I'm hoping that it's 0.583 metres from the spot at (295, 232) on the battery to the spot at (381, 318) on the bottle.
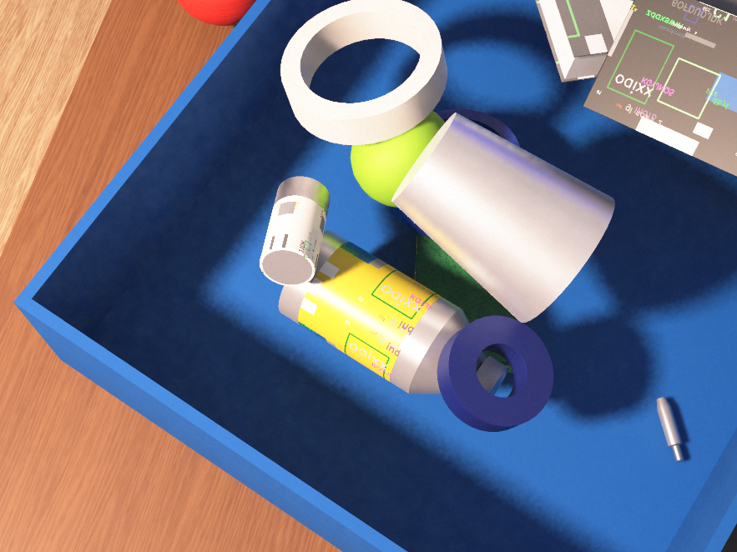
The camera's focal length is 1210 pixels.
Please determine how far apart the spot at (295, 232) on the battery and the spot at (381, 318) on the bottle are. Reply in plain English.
About 0.073 metres, straight-line.
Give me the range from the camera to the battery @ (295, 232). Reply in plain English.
Looks like 0.703 metres.
